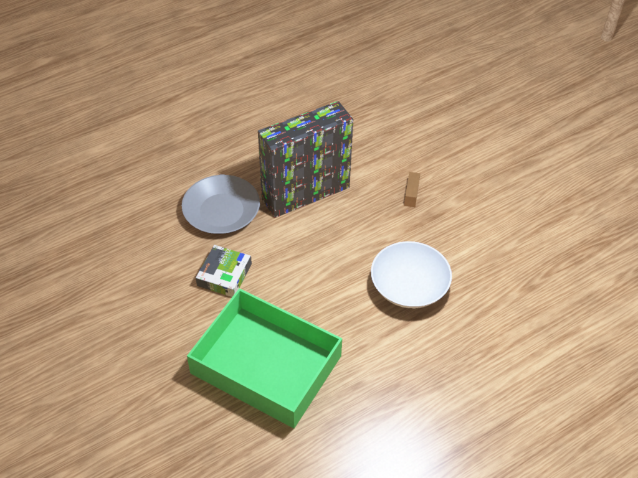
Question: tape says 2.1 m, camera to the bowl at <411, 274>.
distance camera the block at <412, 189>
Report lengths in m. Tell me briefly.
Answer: That's 2.22 m.

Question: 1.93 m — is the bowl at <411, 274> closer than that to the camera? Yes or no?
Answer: No

